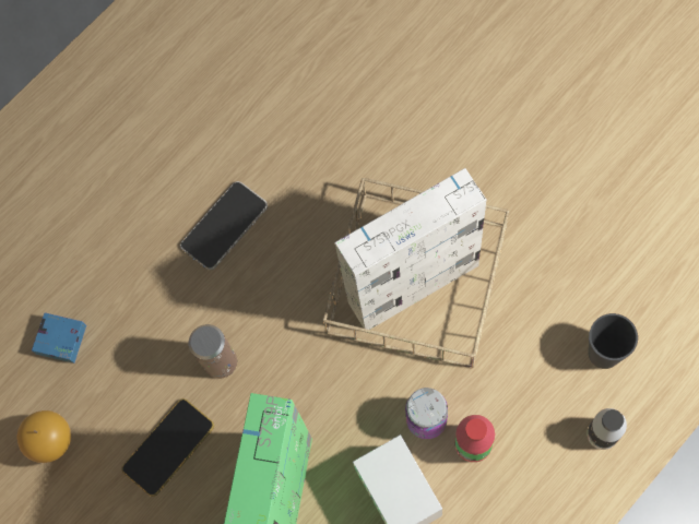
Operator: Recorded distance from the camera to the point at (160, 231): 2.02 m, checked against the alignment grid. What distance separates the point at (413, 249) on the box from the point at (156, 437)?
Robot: 0.52 m
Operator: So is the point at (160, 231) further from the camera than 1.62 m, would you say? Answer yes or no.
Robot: Yes
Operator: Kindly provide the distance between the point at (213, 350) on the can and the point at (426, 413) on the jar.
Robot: 0.32 m
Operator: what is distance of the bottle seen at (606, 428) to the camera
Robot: 1.77 m
